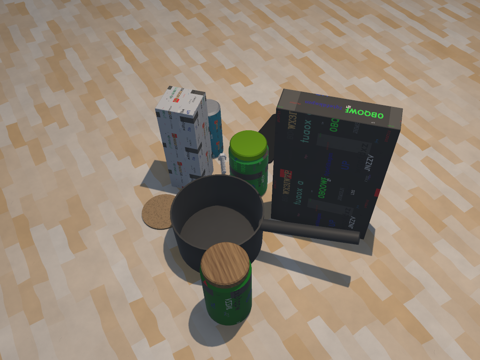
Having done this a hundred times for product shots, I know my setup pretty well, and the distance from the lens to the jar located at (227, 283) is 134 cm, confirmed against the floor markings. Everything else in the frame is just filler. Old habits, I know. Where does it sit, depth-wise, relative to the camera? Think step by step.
Depth = 134.0 cm (given)
There's nothing to calculate: the depth is 134.0 cm.
